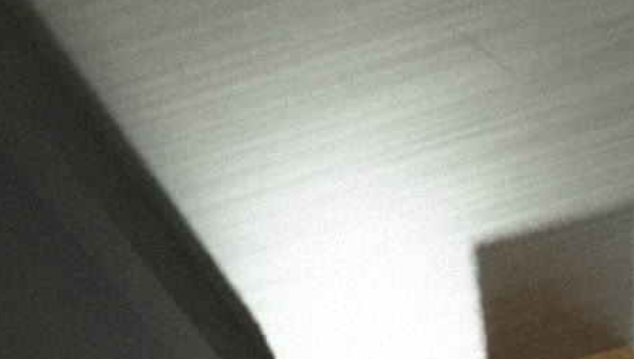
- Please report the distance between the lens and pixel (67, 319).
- 0.168 meters
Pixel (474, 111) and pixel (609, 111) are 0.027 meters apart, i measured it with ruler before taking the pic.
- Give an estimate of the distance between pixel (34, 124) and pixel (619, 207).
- 0.114 meters
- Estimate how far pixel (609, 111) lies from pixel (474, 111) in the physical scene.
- 0.027 meters
